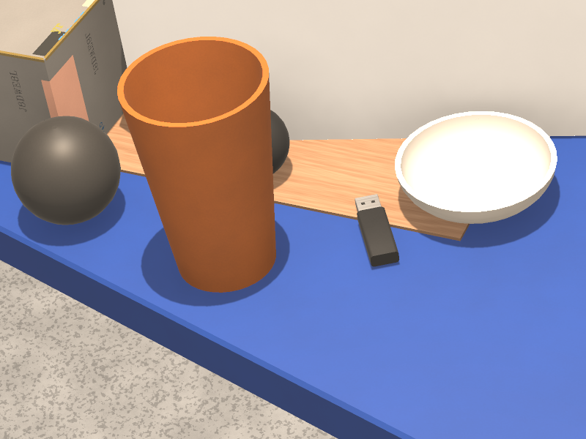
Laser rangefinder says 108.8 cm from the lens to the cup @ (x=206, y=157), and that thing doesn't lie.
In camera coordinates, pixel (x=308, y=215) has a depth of 122.6 cm.
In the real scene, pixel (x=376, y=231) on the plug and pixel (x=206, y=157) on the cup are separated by 15.3 cm, point to point.
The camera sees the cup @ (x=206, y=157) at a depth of 108.8 cm.
